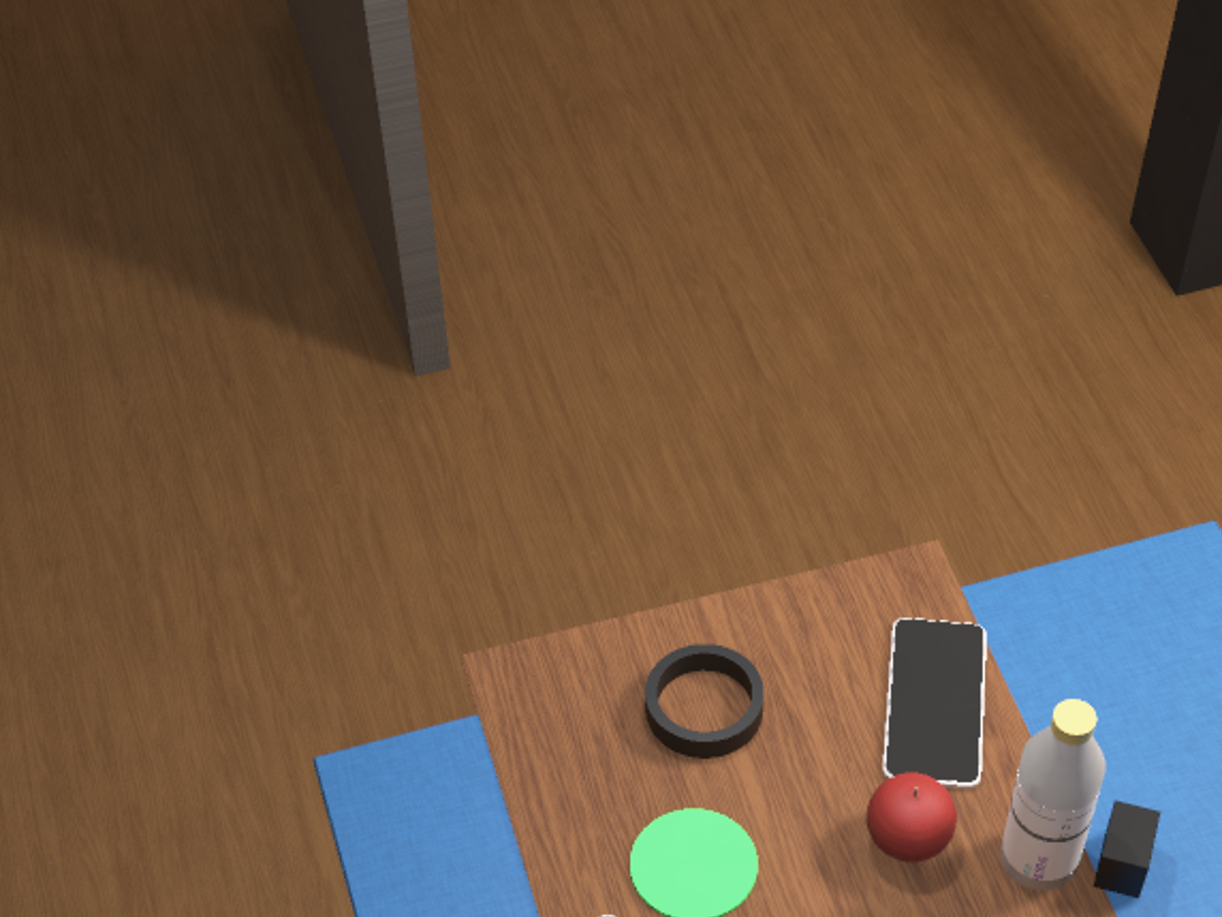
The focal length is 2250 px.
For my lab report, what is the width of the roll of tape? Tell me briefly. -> 0.1 metres
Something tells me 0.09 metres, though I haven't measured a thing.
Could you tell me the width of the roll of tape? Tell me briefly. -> 0.1 metres wide.
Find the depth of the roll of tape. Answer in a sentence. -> I'd say 1.81 metres.
